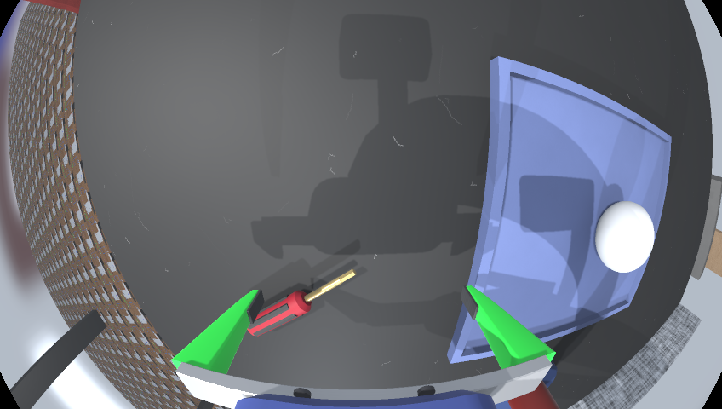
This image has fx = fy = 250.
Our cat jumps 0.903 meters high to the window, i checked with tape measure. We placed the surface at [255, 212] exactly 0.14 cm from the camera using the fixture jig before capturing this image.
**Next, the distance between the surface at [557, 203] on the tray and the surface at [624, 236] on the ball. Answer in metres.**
0.062 meters

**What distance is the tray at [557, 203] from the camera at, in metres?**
0.136 meters

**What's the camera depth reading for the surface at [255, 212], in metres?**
I think there's been a mix-up: it looks like 0.14 meters, not 0.14 cm.

